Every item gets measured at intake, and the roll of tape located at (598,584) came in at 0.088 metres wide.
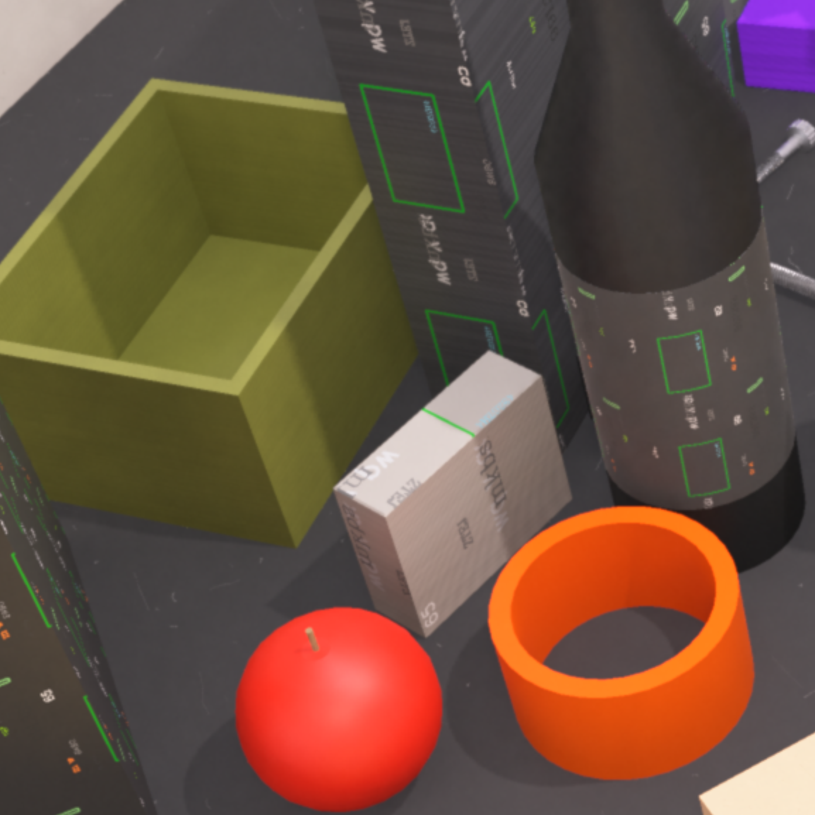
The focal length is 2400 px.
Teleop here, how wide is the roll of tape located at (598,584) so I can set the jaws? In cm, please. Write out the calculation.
Real size = 8.8 cm (your figure)
So the width is 8.8 cm.
